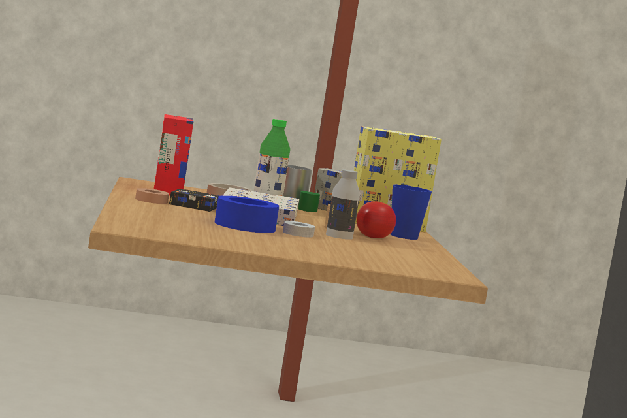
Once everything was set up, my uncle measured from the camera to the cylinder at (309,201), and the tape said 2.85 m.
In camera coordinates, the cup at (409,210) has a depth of 2.66 m.
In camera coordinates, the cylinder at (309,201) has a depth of 2.85 m.
